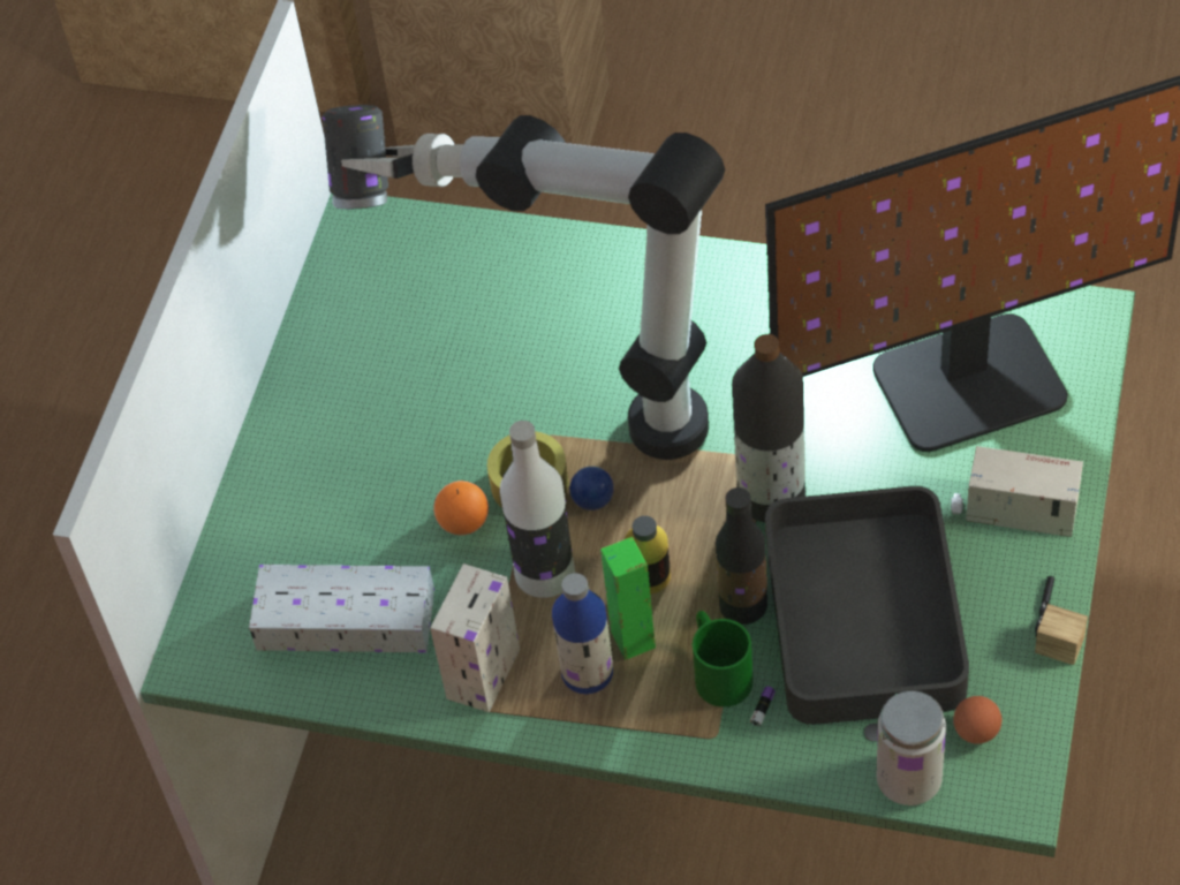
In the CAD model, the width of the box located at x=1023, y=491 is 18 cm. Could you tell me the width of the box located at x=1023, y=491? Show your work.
Physical span = 18.0 cm (your figure)
So the width is 18.0 cm.
